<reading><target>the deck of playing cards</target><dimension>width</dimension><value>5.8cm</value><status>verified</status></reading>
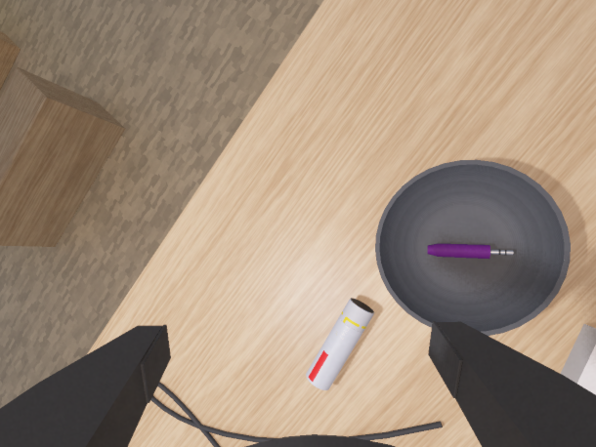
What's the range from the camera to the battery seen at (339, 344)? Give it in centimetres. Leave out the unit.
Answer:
26.9
